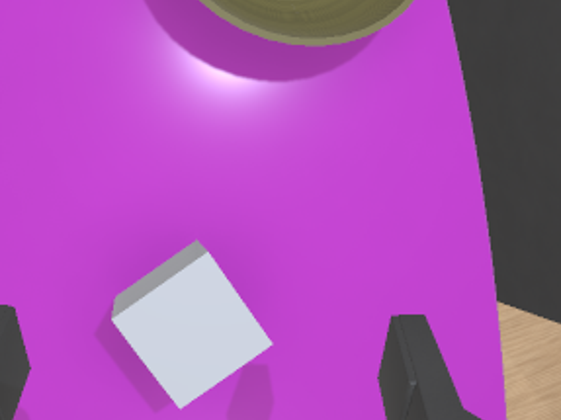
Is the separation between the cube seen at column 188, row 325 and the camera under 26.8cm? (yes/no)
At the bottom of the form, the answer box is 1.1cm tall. Yes
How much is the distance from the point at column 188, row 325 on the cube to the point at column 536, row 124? 69.6cm
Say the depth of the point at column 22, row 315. 24.9cm
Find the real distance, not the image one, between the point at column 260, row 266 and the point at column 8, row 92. 13.2cm
